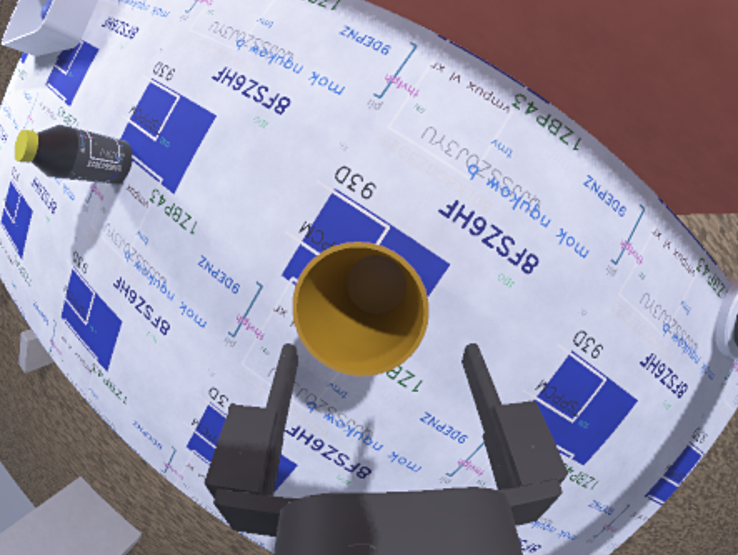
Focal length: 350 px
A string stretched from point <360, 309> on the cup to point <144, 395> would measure 0.302 m.
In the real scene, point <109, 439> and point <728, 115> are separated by 2.649 m, point to point.
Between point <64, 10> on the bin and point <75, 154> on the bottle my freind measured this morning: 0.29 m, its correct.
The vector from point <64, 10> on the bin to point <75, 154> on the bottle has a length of 0.29 m.
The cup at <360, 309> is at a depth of 0.299 m.
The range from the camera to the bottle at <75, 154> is 0.233 m.
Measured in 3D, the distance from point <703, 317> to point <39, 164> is 0.683 m.
